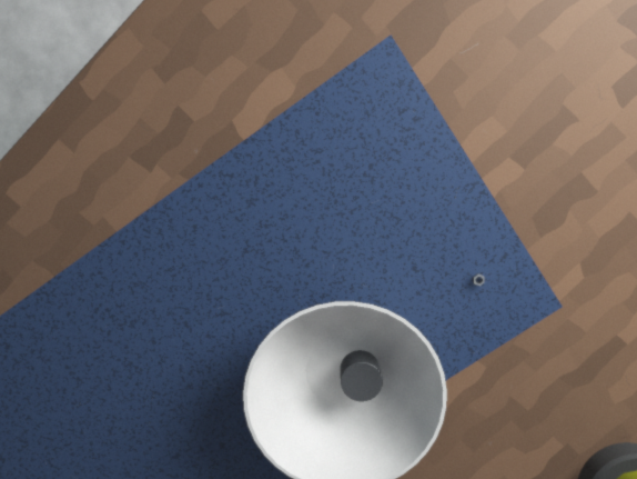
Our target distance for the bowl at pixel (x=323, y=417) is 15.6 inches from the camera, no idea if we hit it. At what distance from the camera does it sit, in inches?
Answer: 18
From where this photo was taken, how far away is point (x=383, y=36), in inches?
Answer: 16.1
